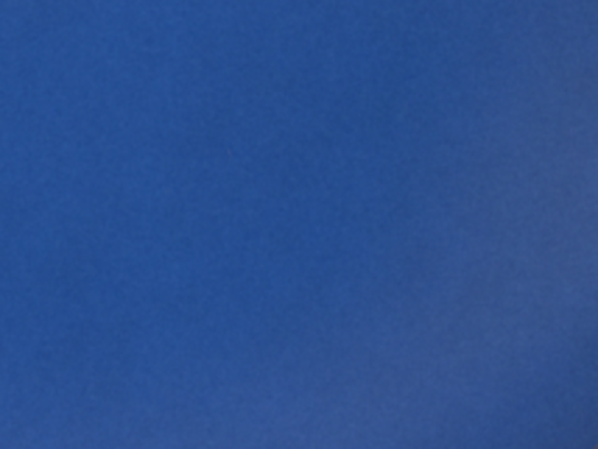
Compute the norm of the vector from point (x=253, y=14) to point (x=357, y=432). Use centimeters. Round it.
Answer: 8 centimeters
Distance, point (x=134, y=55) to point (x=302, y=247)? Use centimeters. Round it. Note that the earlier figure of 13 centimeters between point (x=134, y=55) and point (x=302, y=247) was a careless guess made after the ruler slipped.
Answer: 5 centimeters
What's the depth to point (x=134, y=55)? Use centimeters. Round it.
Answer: 23 centimeters
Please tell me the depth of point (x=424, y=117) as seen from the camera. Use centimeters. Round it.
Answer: 28 centimeters
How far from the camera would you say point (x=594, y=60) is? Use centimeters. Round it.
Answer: 32 centimeters
